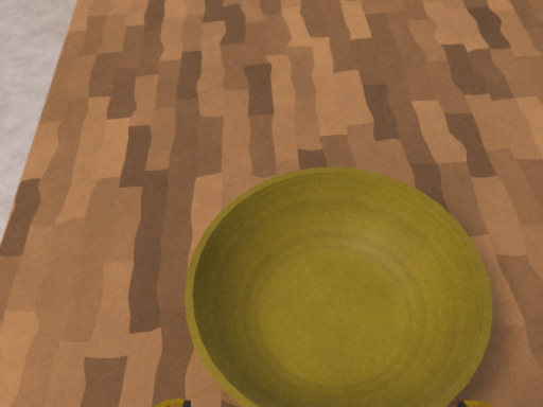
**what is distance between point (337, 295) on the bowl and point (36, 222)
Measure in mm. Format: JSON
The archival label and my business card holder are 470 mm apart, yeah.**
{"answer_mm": 151}

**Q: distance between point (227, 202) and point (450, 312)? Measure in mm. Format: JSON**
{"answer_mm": 114}

